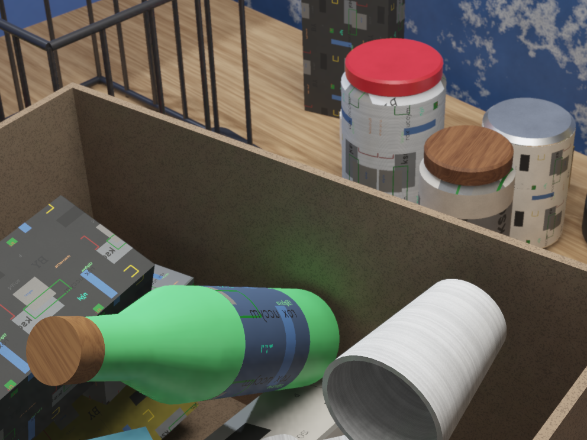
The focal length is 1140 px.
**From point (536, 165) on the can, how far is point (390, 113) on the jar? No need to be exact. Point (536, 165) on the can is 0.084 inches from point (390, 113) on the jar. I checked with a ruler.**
It looks closer to 5 inches, so I'd double-check that 0.084 inches.

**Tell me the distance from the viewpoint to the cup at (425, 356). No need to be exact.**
about 21 inches

